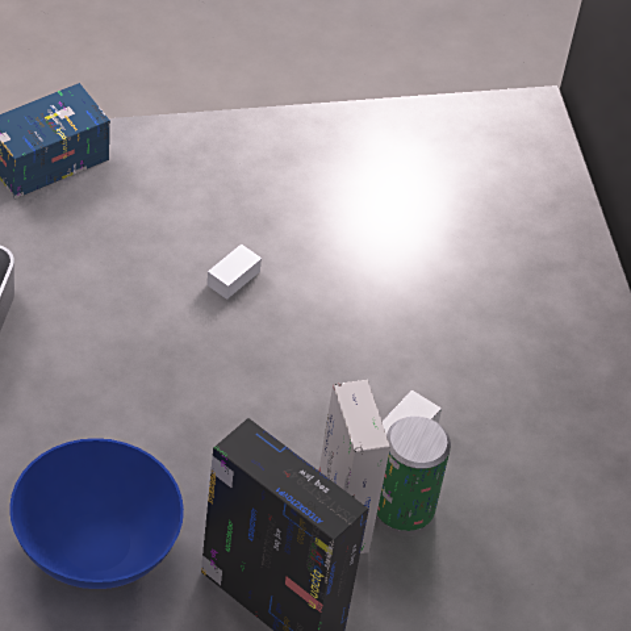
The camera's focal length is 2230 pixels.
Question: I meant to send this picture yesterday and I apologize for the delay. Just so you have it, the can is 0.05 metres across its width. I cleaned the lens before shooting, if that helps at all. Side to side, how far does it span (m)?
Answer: 0.05 metres

